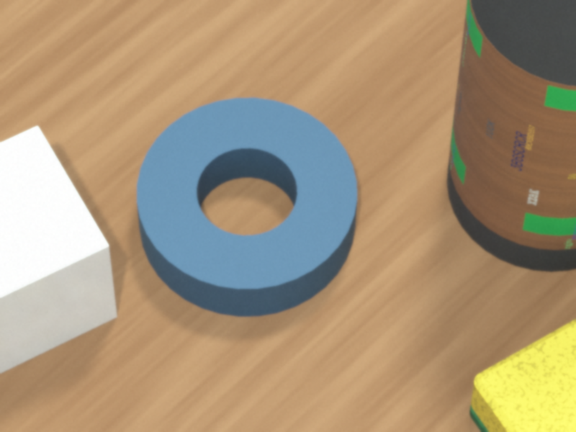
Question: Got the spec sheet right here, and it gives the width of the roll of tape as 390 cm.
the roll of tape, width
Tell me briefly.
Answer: Roughly 6.9 cm. The 390 cm figure must have the wrong number or unit.

